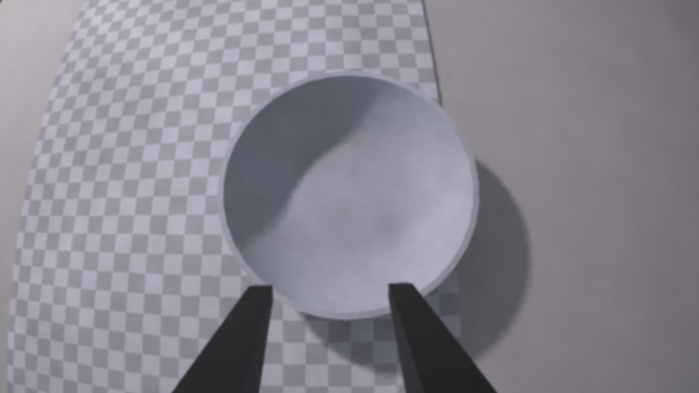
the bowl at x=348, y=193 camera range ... 22.1 cm
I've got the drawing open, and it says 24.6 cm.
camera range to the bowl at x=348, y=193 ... 24.6 cm
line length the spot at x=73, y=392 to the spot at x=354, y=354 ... 18.9 cm
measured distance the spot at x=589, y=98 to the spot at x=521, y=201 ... 10.9 cm
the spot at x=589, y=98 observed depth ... 27.5 cm
